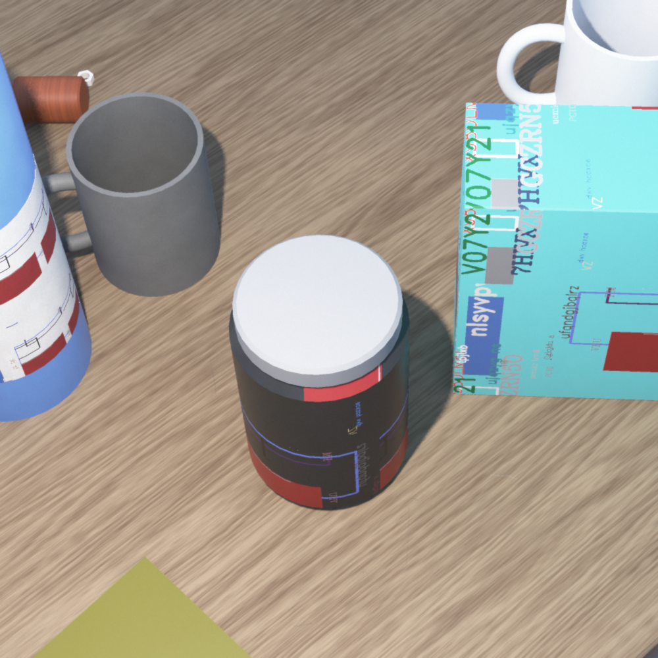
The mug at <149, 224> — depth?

approximately 30.8 inches

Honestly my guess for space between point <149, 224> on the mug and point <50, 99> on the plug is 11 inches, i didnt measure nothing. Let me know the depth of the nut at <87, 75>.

approximately 36.8 inches

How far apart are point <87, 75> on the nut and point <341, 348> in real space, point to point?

approximately 14.5 inches

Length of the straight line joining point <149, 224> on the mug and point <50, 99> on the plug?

approximately 6.3 inches

